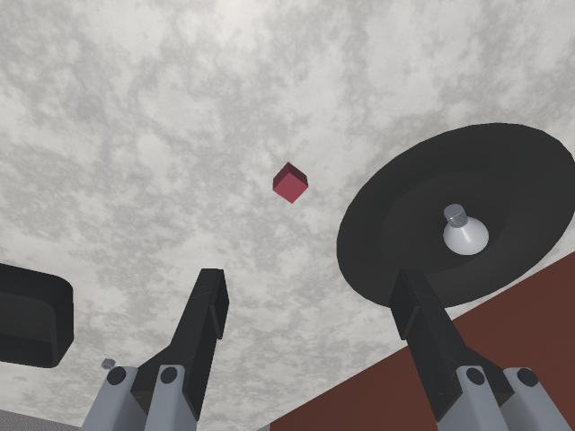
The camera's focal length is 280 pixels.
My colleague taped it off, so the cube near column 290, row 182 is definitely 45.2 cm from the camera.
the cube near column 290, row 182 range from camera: 45.2 cm.
